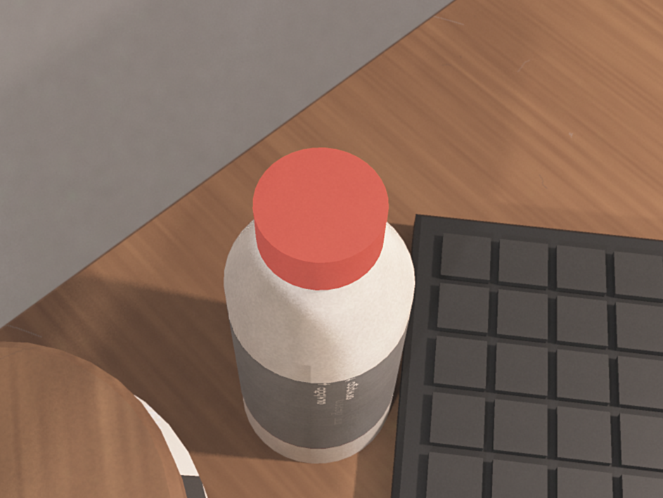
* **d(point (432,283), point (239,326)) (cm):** 9.8
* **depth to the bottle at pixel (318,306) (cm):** 22
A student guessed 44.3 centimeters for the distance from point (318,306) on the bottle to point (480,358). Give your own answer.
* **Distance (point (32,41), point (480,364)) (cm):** 113.1
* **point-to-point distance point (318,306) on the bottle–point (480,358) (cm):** 9.6
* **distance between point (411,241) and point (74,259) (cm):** 85.2
